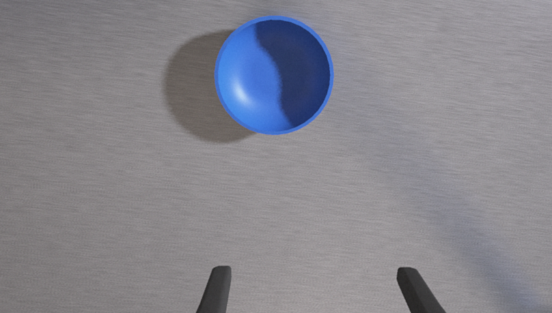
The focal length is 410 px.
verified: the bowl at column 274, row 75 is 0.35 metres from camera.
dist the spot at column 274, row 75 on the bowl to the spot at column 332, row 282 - 0.23 metres
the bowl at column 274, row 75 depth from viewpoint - 0.35 metres
